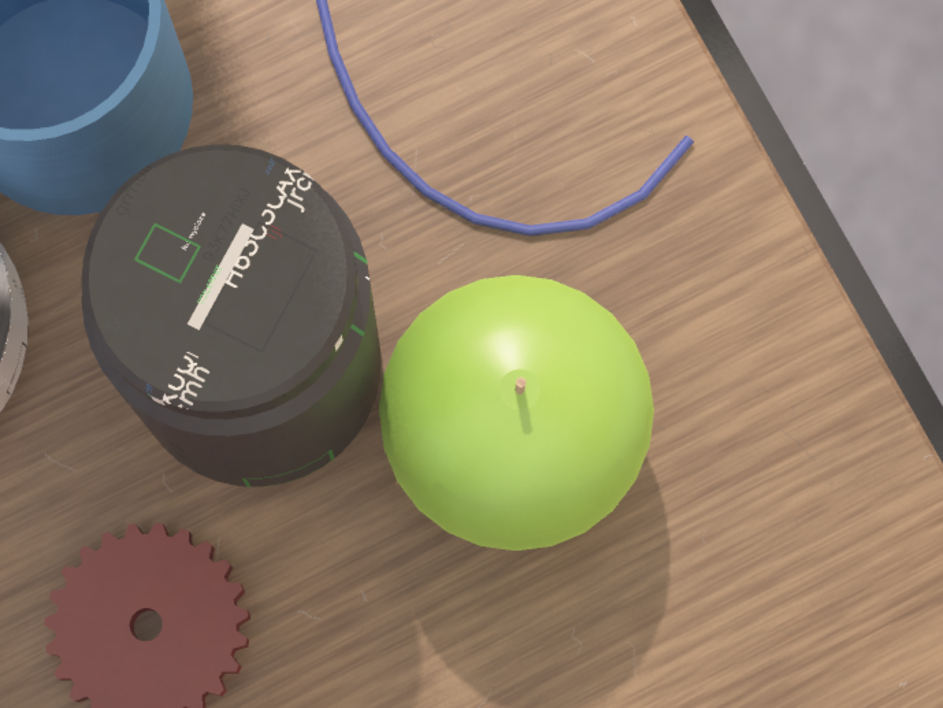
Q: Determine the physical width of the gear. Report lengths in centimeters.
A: About 5.2 centimetres
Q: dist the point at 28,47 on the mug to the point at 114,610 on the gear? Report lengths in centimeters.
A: About 16.6 centimetres
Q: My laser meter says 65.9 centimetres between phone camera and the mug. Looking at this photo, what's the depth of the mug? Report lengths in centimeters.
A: 65.9 centimetres
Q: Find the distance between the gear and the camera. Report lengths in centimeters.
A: About 61.5 centimetres
